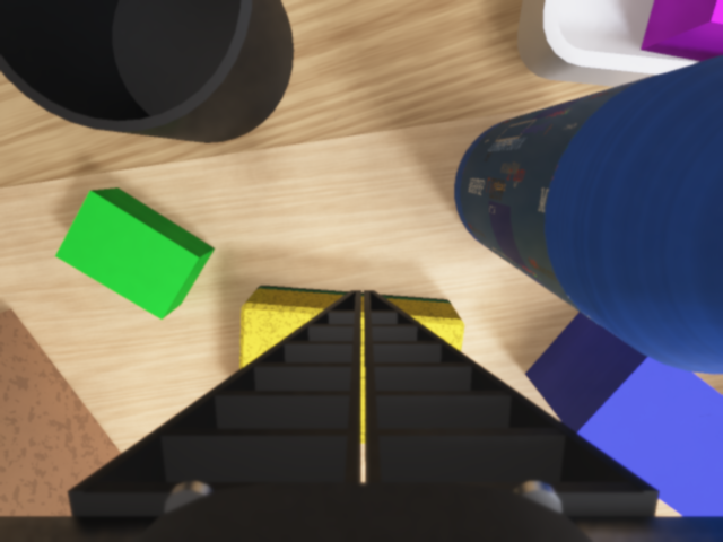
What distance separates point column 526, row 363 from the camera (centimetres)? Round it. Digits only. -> 24
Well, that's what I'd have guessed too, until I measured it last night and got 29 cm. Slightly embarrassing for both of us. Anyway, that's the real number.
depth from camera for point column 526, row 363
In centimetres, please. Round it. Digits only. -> 29
